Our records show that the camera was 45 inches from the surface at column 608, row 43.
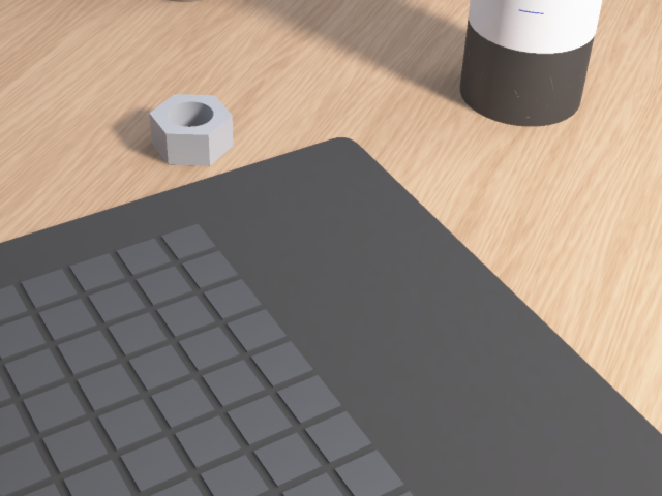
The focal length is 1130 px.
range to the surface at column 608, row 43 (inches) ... 45
